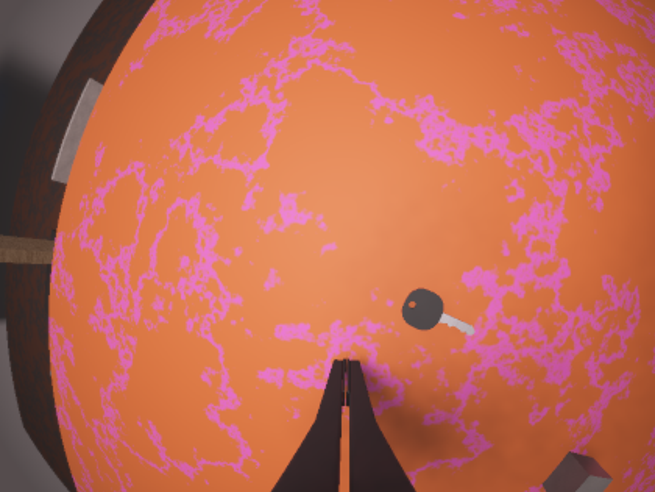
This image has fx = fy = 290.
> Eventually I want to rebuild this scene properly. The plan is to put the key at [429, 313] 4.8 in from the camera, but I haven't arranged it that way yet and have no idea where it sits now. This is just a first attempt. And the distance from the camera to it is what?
6.1 in
